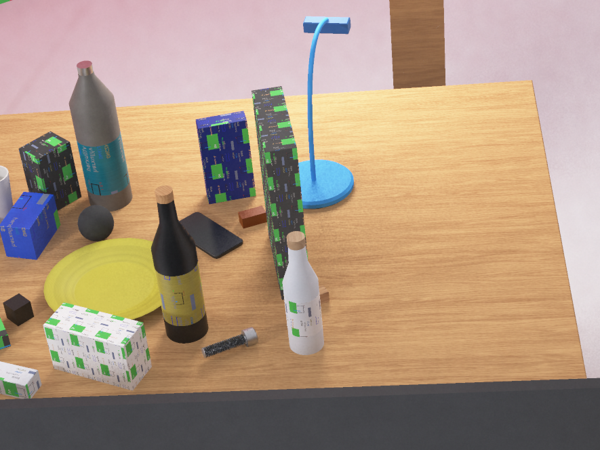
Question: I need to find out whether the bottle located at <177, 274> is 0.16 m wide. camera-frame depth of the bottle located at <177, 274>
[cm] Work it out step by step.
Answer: True span ≈ 7.4 cm
Edge pixels: (154, 267), (197, 260)
Span in the image = √((197 − 154)² + (267 − 260)²) = 44 px
Focal length ≈ 1450 px
Distance from the camera = focal length × true span ÷ span in the image = 1450 × 7.4 ÷ 44 = 243.9 cm
